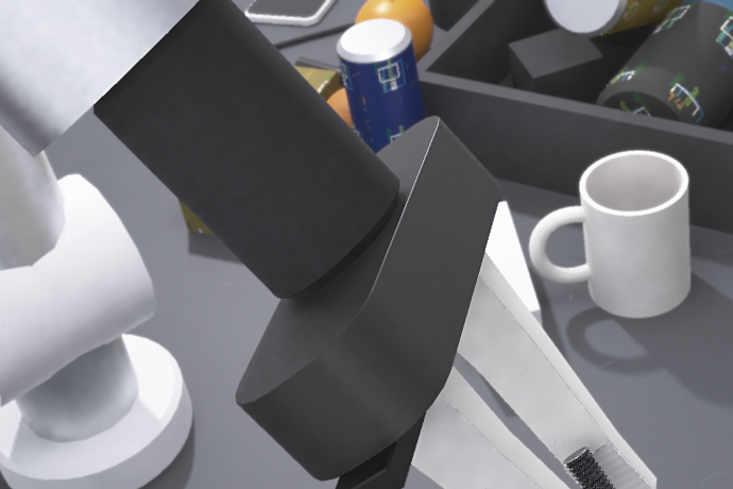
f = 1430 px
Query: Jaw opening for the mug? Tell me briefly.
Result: That'd be about 97 millimeters.
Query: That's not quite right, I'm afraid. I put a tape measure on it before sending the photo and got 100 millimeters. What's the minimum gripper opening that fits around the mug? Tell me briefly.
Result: 100 millimeters wide.
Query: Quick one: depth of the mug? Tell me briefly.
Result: It's 915 millimeters away.
